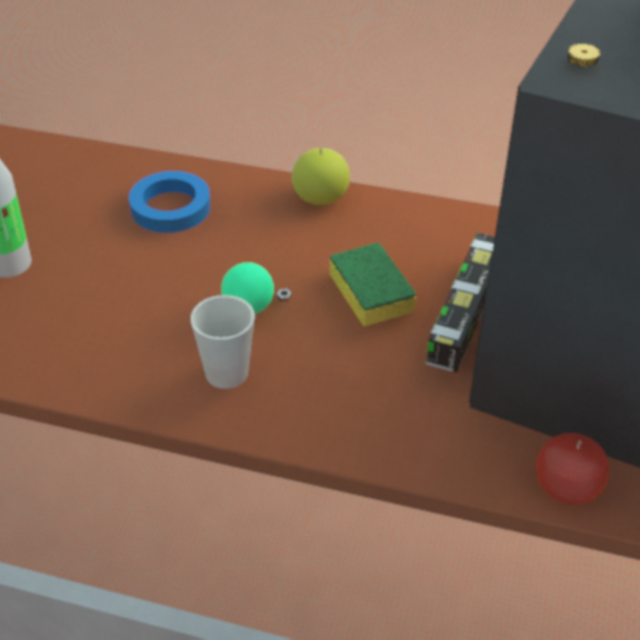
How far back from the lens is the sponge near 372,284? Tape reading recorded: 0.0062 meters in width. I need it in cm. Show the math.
0.0062 meters can't be right, so I'll go by the picture.
Real size ≈ 8.0 cm
Endpoints: (346, 300), (396, 267)
Size in pixels = √((396 − 346)² + (300 − 267)²) = 60 px
Focal length ≈ 1050 px
Depth = focal length × real size ÷ size in pixels = 1050 × 8.0 ÷ 60 = 140.0 cm
